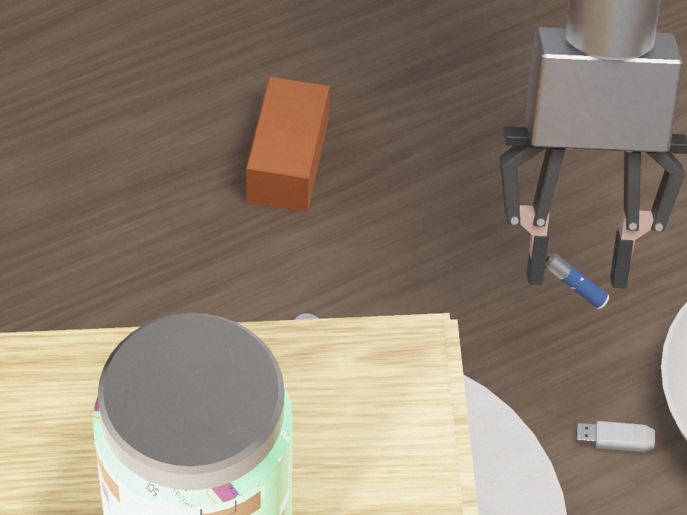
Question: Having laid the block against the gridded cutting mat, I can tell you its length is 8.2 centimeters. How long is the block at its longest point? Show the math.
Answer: Actual size ≈ 8.2 cm, as given
No estimate is needed, so the answer is 8.2 cm.
